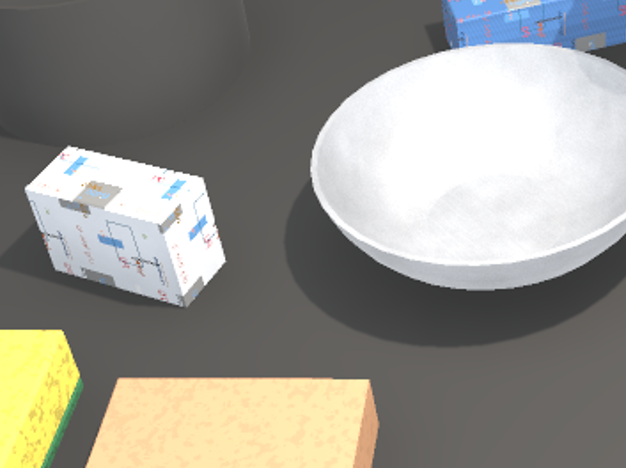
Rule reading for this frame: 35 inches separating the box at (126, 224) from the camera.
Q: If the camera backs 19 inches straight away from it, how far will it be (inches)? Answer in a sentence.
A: It works out to 54 inches.
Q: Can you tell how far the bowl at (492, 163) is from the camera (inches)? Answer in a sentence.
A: The camera depth at the bowl at (492, 163) is 37.9 inches.
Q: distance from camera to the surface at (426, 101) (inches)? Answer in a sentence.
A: The depth of the surface at (426, 101) is 38.3 inches.
